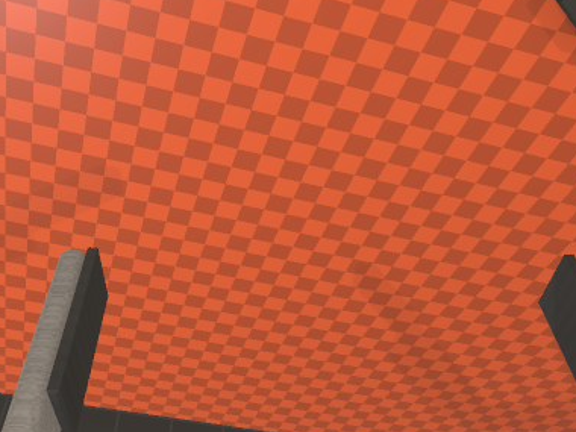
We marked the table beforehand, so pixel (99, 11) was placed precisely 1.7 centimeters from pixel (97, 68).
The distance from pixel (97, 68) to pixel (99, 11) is 1.7 centimeters.
